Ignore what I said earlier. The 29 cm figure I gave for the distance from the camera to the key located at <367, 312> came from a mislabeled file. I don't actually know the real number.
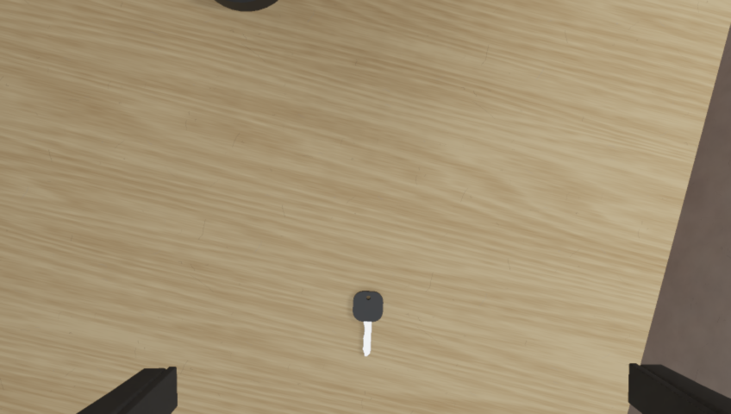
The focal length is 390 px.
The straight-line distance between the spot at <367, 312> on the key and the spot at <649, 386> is 28 cm.
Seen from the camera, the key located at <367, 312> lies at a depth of 36 cm.
